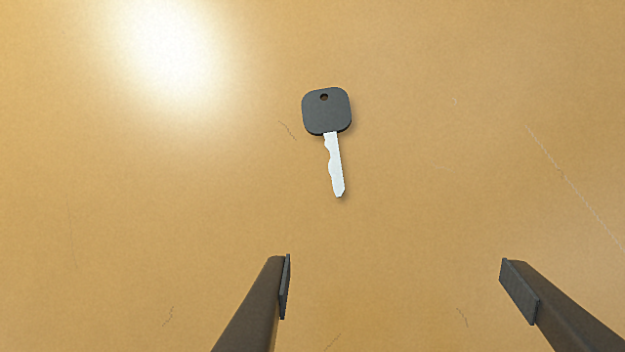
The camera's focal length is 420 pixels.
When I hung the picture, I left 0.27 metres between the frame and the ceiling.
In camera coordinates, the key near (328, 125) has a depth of 0.19 metres.
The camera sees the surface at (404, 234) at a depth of 0.18 metres.
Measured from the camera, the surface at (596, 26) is 0.19 metres away.
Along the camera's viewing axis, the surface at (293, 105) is 0.2 metres out.
